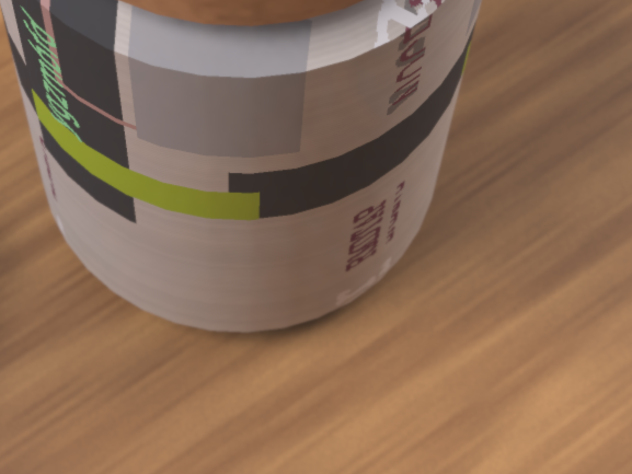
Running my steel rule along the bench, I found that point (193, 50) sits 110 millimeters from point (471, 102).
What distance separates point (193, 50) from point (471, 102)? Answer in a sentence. I get 110 millimeters.
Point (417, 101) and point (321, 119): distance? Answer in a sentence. It comes to 17 millimeters.
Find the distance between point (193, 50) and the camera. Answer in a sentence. That's 193 millimeters.
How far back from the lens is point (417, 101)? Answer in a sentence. That's 220 millimeters.
